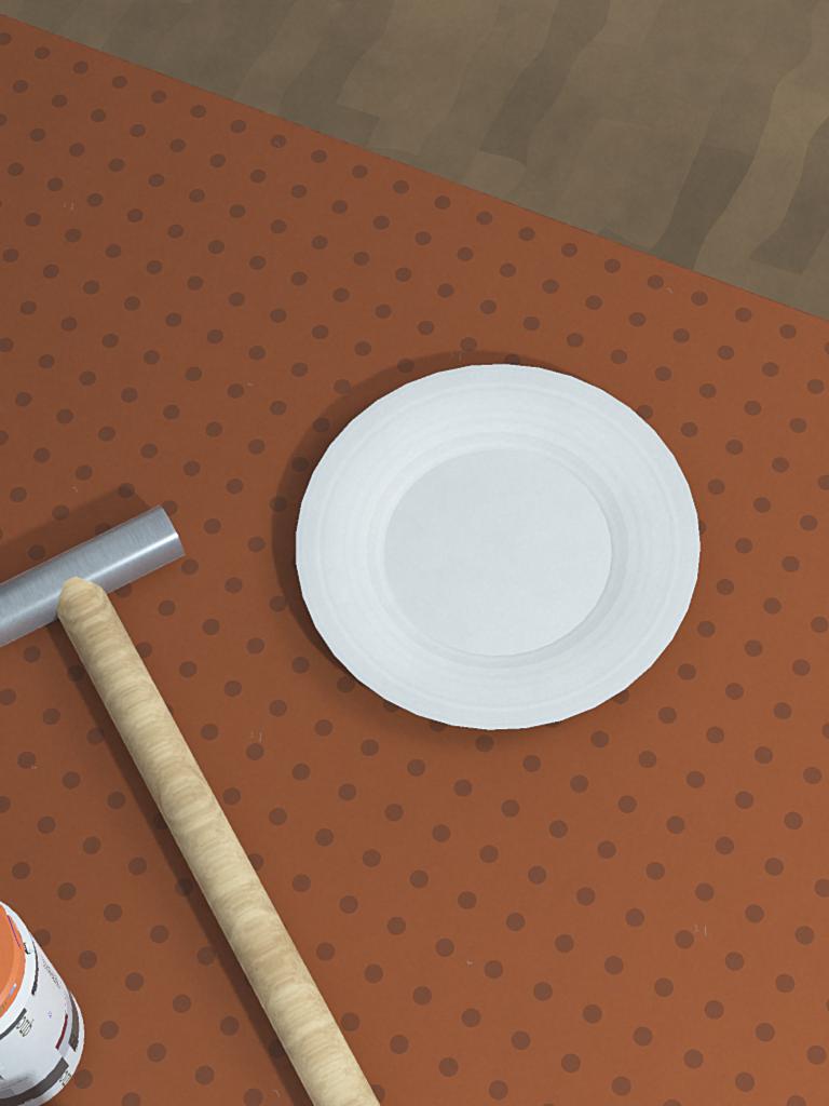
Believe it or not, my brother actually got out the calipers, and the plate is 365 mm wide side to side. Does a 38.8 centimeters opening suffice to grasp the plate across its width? yes
